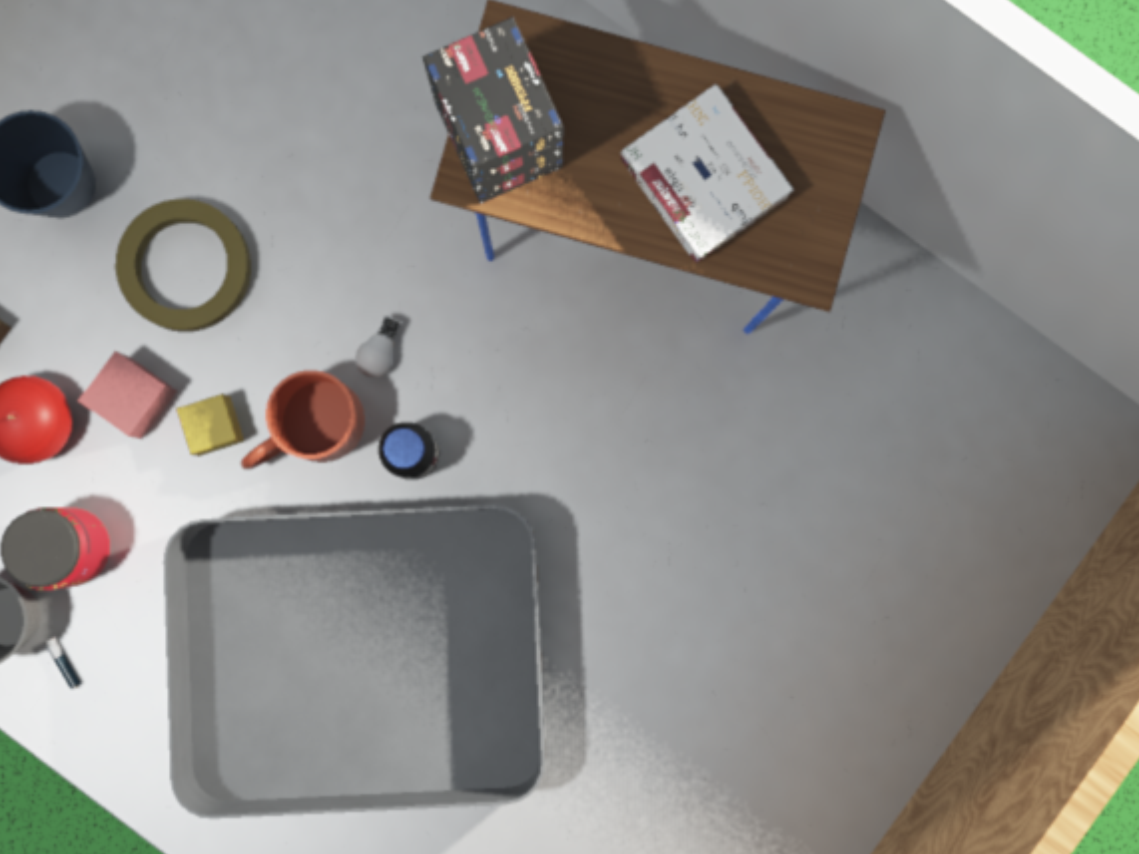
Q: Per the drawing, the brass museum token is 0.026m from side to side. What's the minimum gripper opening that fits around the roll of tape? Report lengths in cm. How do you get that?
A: Depth: about 150.7 cm
Endpoints: (116, 265), (250, 265)
Size in pixels = 250 - 116 = 134 px
Focal length: about 1830 px
Actual size = depth * size in pixels / focal length = 150.7 * 134 / 1830 = 11.0 cm
